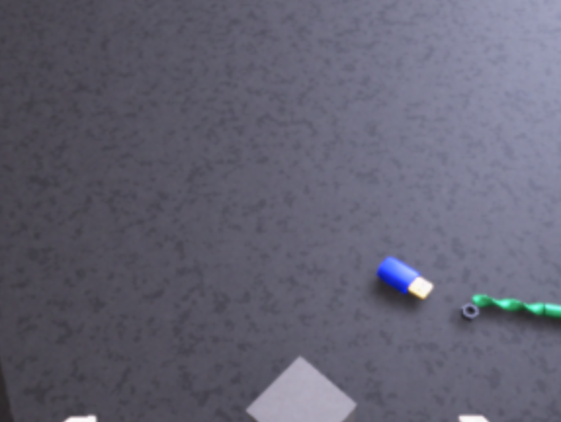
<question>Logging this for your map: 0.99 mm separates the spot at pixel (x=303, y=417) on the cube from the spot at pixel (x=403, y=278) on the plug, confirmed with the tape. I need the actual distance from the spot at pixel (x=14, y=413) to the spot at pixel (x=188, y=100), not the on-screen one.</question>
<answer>304 mm.</answer>
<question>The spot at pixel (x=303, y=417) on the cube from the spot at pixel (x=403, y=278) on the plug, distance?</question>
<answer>That 0.99 mm doesn't fit this picture. I'd estimate 126 mm.</answer>
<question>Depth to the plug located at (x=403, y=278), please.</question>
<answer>307 mm.</answer>
